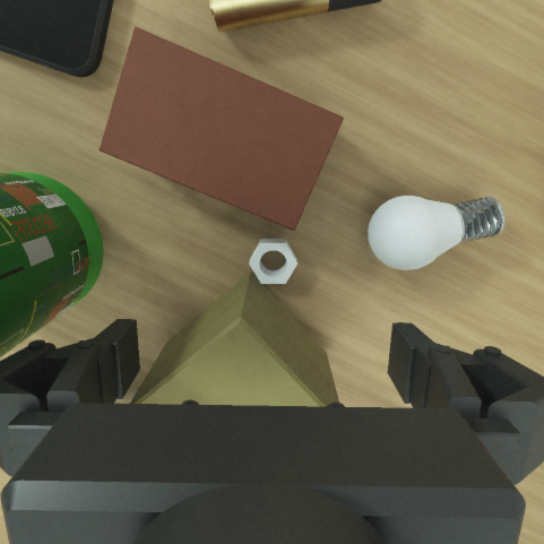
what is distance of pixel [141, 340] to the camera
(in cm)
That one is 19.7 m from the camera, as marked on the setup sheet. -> About 19.7 centimeters, going by the photo. Is 19.7 m a typo?
